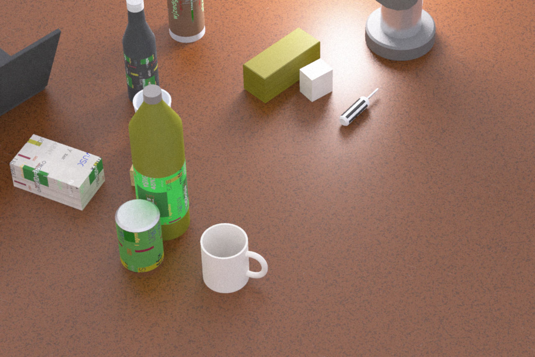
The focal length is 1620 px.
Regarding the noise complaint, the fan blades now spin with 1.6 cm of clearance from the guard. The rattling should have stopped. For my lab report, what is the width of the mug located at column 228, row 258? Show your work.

Depth ≈ 266.2 cm
Endpoints: (202, 270), (248, 245)
Size in pixels = √((248 − 202)² + (270 − 245)²) = 52 px
Physical size = depth × size in pixels / focal length = 266.2 × 52 / 1620 = 8.5 cm
